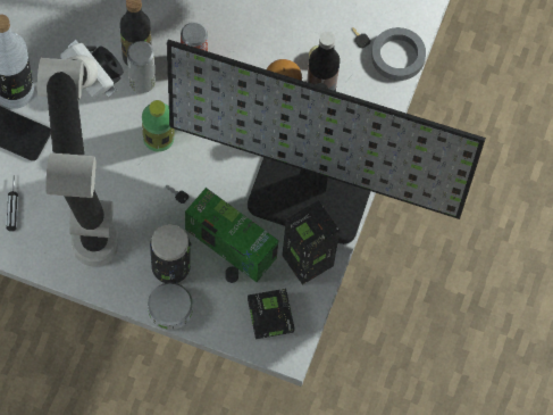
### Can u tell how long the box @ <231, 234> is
0.19 meters.

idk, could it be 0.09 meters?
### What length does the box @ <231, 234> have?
0.19 meters.

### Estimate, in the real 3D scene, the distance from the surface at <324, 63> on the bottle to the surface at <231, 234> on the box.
0.38 meters.

